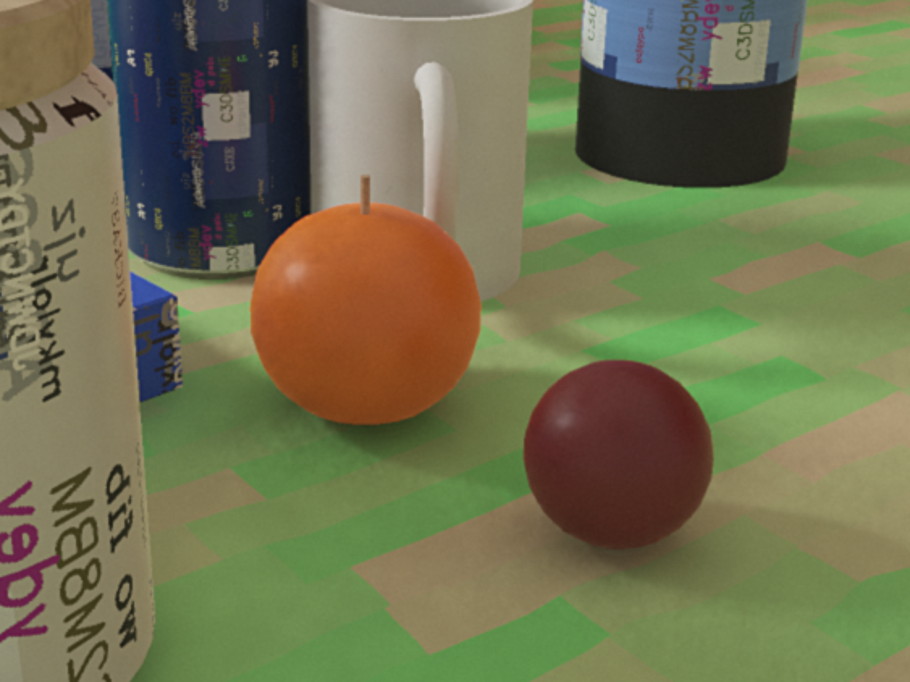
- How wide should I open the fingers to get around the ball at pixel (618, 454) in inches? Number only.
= 1.6
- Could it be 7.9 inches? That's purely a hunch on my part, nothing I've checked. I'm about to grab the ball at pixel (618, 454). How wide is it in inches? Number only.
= 1.6
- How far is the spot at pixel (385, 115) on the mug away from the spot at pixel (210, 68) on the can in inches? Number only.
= 2.3
